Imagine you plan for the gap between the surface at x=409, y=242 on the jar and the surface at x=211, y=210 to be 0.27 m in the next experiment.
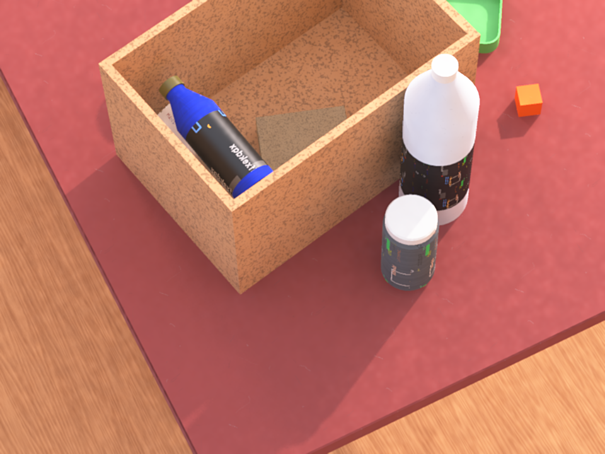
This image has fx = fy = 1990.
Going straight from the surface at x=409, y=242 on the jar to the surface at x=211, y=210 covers 0.24 m.
